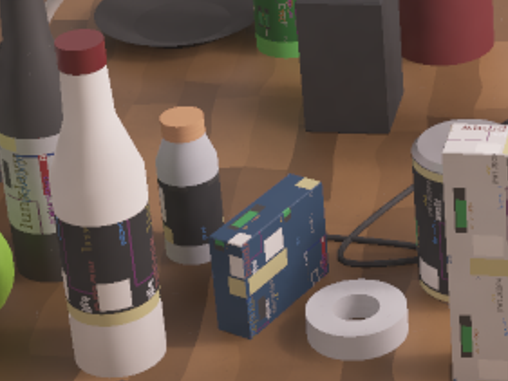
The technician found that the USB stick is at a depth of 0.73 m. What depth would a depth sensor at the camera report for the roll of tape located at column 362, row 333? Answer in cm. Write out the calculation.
True size ≈ 6.7 cm
Endpoints: (306, 320), (407, 320)
Size in pixels = 407 − 306 = 101 px
Focal length ≈ 2090 px
Depth = focal length × true size / size in pixels = 2090 × 6.7 / 101 = 138.6 cm
